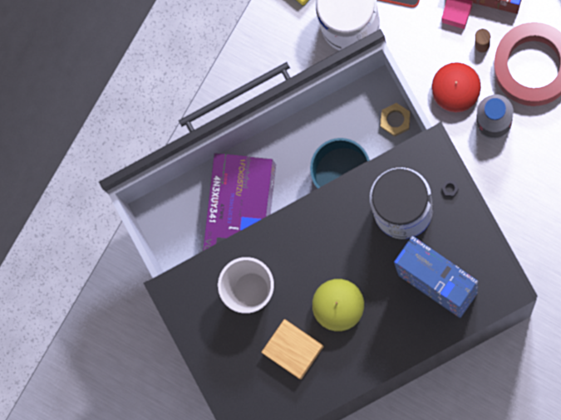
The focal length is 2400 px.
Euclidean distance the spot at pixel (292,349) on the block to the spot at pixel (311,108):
0.39 m
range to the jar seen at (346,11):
3.34 m
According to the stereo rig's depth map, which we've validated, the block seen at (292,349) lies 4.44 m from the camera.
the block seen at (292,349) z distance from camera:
4.44 m
